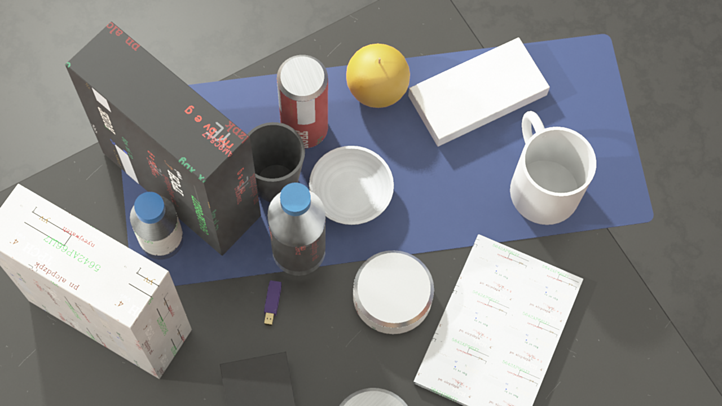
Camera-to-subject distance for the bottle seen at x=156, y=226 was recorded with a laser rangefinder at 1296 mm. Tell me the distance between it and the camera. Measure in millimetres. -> 1296
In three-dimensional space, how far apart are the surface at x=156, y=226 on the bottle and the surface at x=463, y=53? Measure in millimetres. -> 420
